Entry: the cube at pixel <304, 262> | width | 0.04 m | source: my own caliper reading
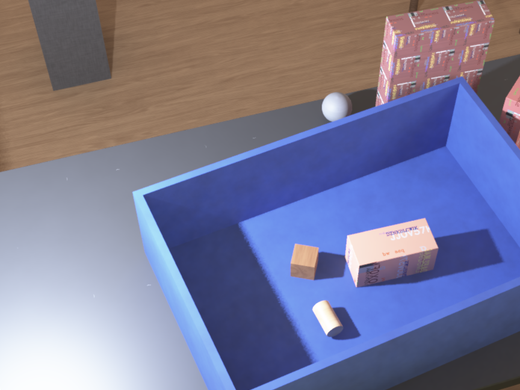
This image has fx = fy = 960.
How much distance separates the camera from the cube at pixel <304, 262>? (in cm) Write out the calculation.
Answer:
Real size = 4.0 cm, as given
Edges: (291, 259), (316, 264)
Size in pixels = √((316 - 291)² + (264 - 259)²) = 25 px
Distance = focal length × real size / size in pixels = 960 × 4.0 / 25 = 153.6 cm
